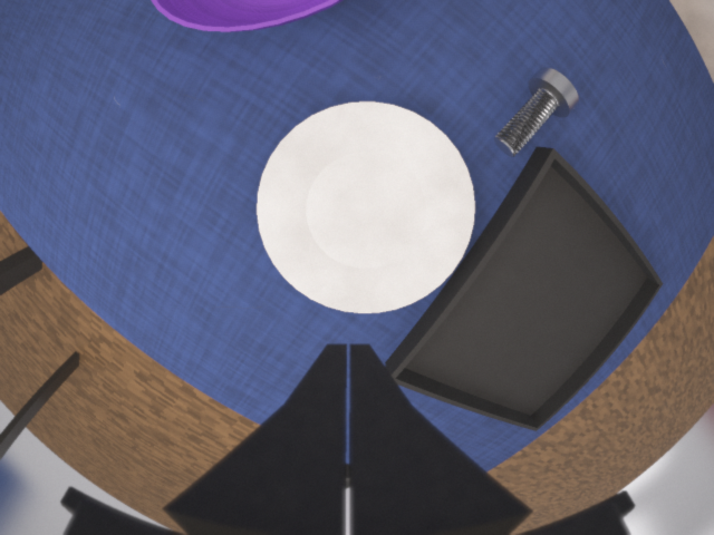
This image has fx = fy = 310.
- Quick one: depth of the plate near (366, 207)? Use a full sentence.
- The camera is separated from the plate near (366, 207) by 22 cm.
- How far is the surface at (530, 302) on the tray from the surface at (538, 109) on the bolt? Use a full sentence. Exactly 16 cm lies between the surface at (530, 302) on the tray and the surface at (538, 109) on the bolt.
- As the crow flies, the surface at (530, 302) on the tray to the surface at (538, 109) on the bolt is 16 cm.
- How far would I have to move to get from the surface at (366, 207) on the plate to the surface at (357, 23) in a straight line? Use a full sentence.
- As the crow flies, the surface at (366, 207) on the plate to the surface at (357, 23) is 13.2 cm.
